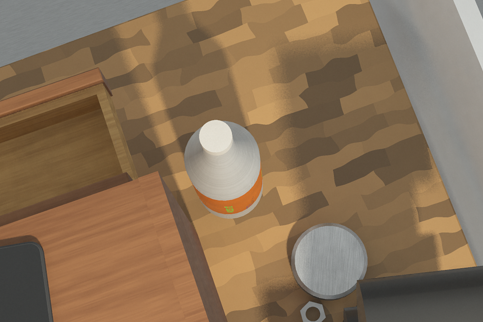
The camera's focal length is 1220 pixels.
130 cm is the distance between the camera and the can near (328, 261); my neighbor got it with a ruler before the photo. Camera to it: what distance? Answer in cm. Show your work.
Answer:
Distance ≈ 130.0 cm (your figure)
There's nothing to calculate: the depth is 130.0 cm.
